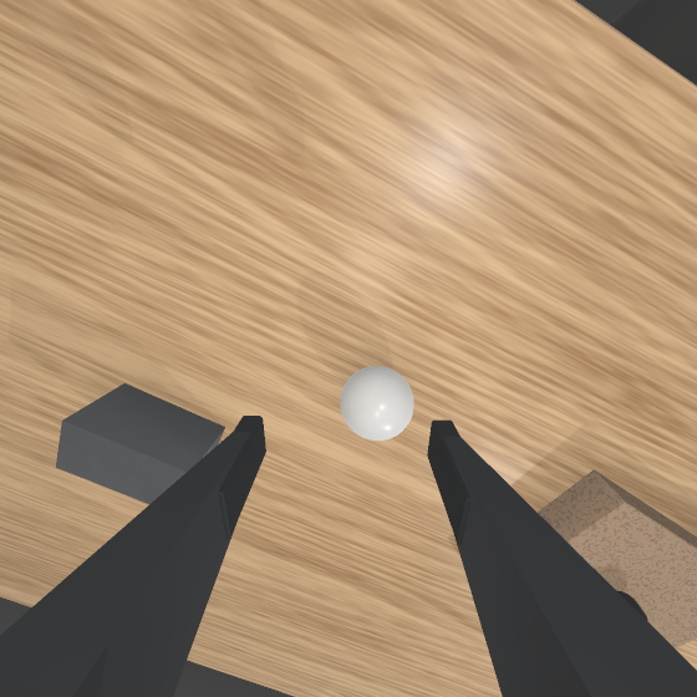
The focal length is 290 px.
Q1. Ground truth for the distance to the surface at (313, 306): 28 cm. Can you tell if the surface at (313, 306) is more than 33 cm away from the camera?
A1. Nope.

